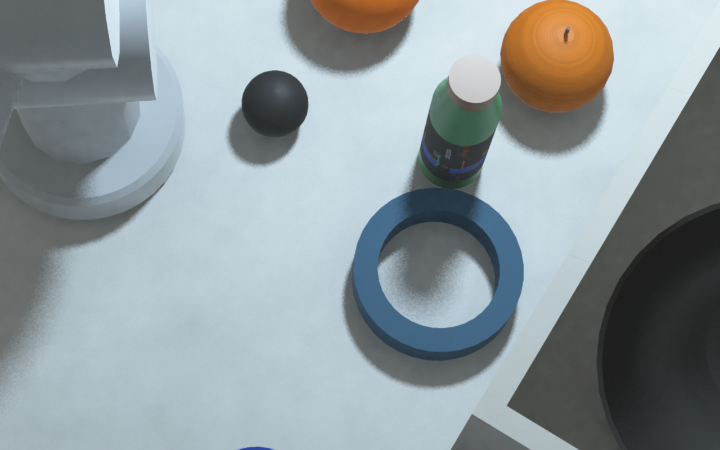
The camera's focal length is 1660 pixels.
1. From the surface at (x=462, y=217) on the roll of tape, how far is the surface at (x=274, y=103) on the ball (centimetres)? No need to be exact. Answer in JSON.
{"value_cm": 14}
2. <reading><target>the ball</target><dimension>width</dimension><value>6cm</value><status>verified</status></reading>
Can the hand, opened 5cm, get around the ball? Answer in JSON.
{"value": false}
